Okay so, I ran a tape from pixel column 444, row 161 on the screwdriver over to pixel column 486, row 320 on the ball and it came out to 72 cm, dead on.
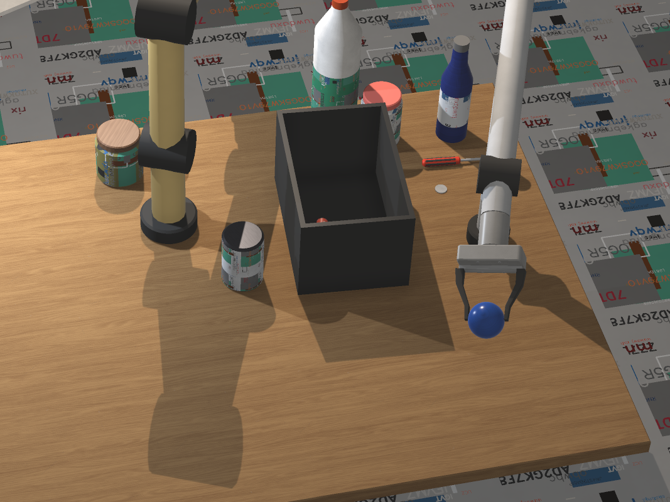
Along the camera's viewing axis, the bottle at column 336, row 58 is 336 cm out.
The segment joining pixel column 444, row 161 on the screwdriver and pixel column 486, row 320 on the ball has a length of 72 cm.
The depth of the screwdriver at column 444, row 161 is 346 cm.
